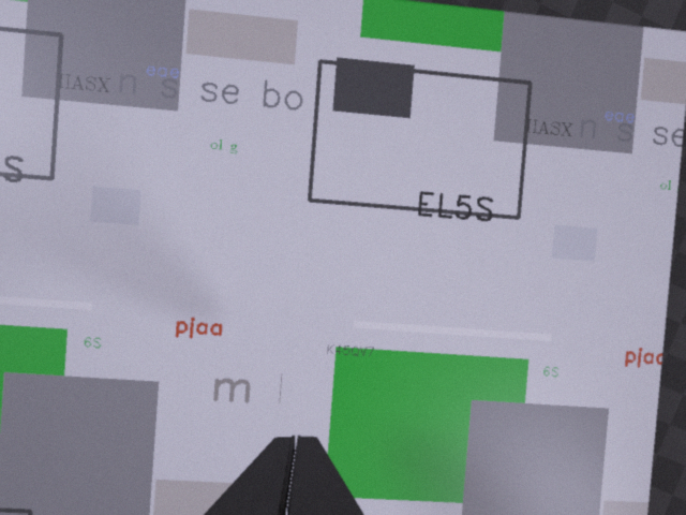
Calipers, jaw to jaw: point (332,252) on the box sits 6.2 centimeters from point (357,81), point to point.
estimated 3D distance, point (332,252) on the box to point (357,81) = 6.2 centimeters
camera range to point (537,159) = 19.1 centimeters
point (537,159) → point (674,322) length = 13.5 centimeters
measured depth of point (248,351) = 18.6 centimeters
